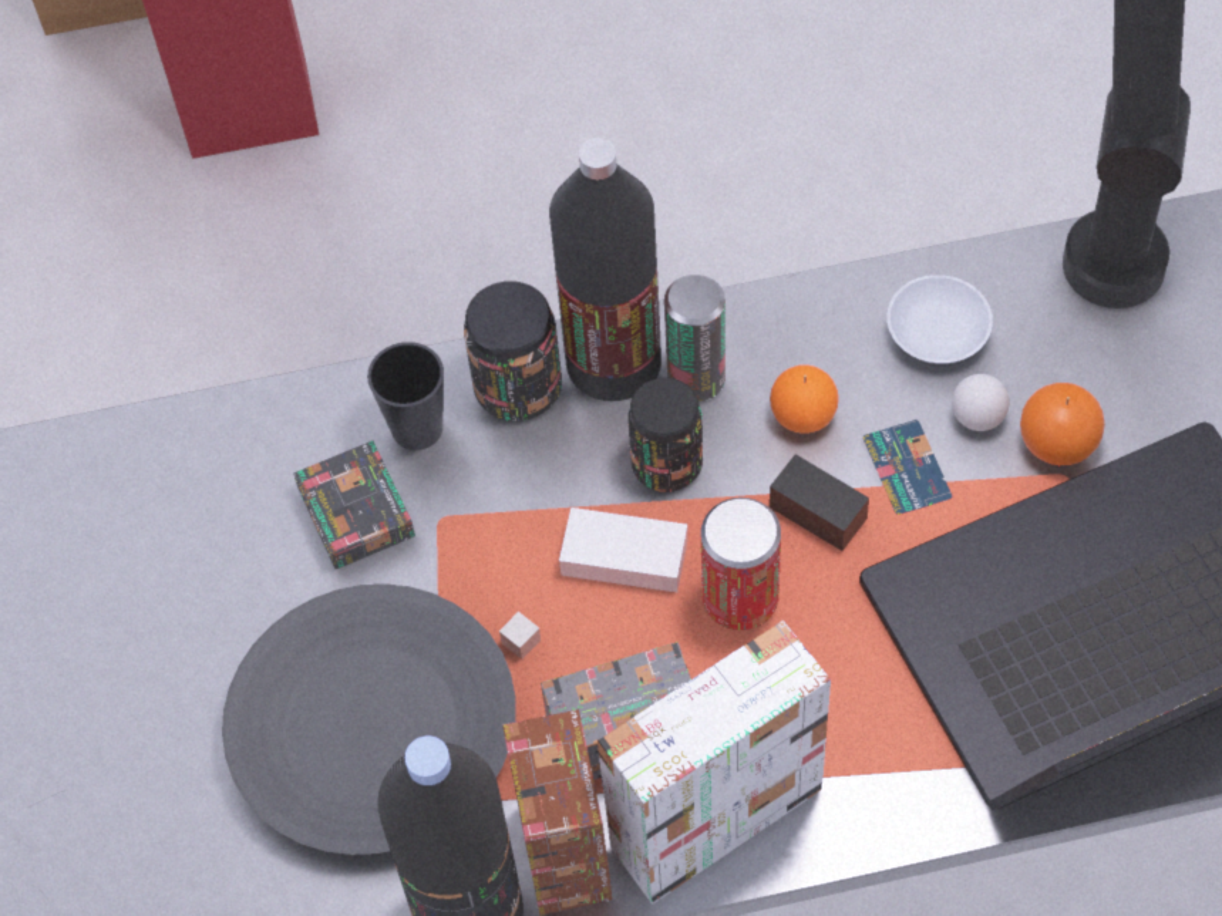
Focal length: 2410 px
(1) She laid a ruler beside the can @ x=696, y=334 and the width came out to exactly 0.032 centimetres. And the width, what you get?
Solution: About 5 centimetres, going by the photo. Is 0.032 centimetres a typo?
